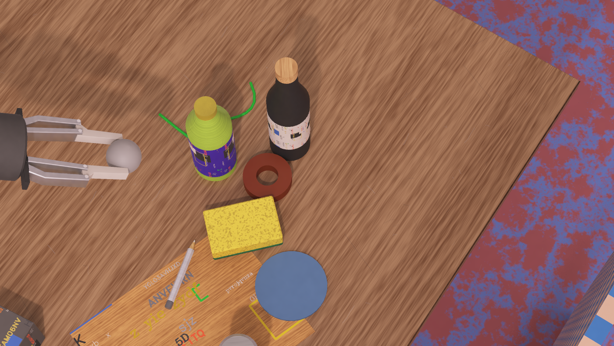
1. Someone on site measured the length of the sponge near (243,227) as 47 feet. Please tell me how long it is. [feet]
47 feet can't be right. It looks like about 0.3 feet.
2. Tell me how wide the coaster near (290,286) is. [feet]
0.3 feet
